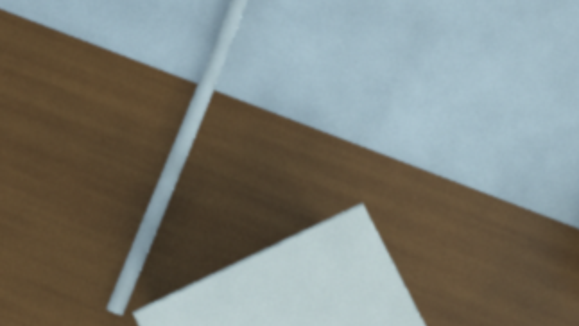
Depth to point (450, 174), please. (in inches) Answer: 11.9 in
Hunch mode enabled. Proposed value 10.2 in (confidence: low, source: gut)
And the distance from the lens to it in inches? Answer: 11.9 in
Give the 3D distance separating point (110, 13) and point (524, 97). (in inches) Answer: 7 in
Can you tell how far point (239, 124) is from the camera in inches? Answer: 11.5 in
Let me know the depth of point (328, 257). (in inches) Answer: 8.6 in
